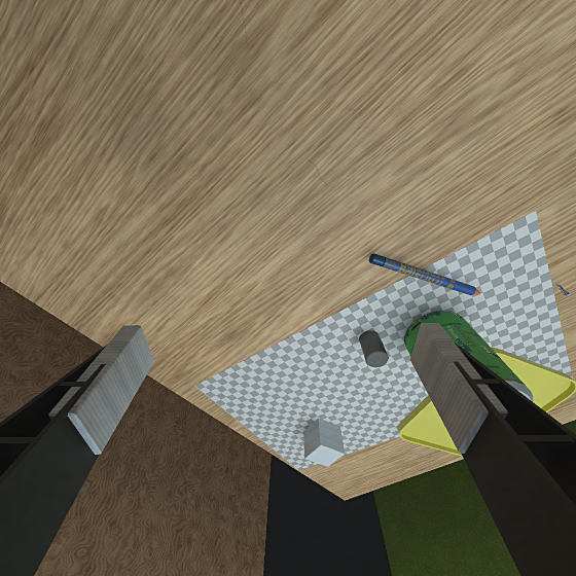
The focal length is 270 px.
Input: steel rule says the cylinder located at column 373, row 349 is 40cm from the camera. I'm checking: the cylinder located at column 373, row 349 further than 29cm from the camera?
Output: Yes.
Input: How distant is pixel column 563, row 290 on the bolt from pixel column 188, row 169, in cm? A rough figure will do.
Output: About 54cm.
